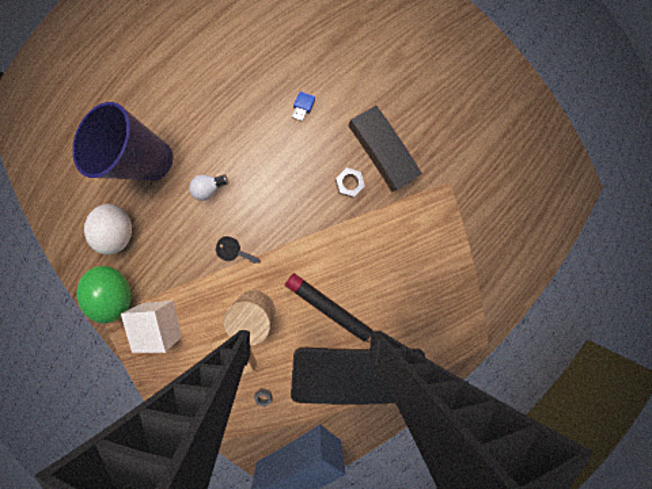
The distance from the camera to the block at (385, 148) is 0.27 meters.
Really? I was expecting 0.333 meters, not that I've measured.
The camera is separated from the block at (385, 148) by 0.27 meters.
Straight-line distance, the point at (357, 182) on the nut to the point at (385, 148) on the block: 0.044 meters.
